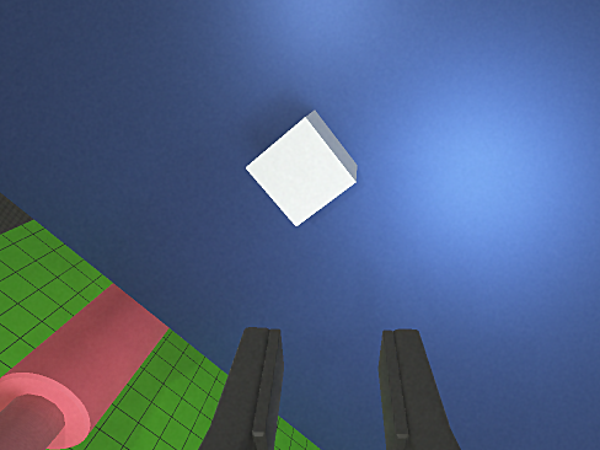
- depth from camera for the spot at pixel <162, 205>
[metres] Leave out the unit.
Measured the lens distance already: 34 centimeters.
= 0.34
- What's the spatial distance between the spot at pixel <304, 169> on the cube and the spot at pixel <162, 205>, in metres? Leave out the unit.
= 0.143
